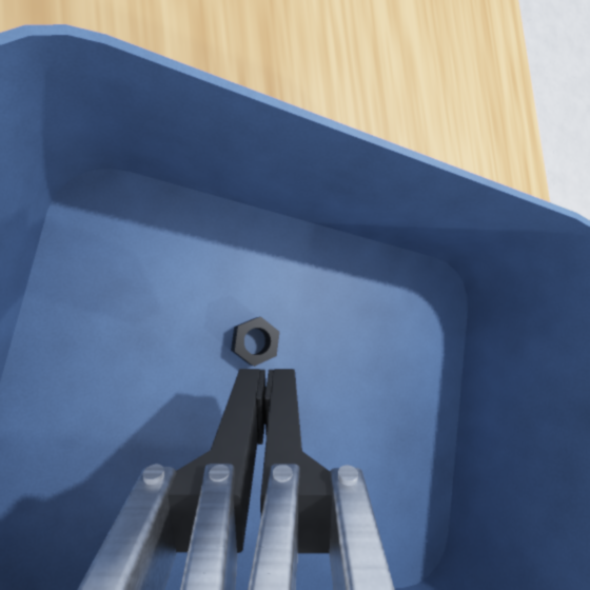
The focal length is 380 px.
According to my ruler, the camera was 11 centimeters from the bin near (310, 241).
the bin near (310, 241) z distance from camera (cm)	11
